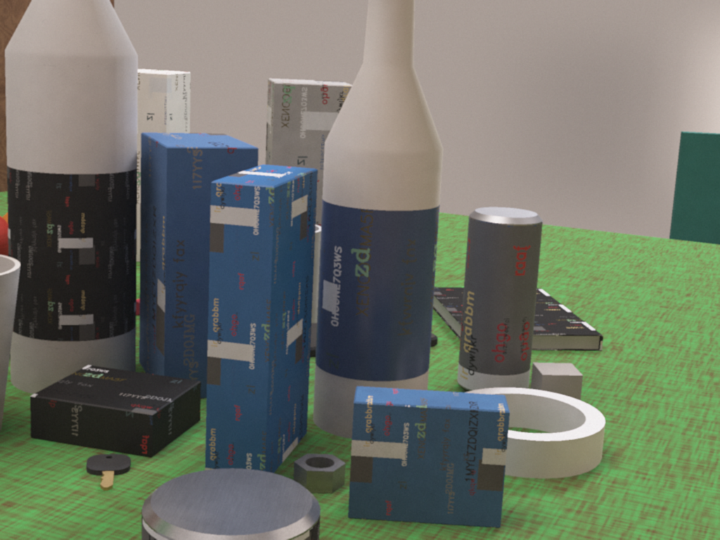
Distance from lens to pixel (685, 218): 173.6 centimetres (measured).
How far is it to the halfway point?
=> 86.8 centimetres
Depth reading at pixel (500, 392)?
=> About 65.4 centimetres
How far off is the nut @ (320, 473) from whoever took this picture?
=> About 54.8 centimetres
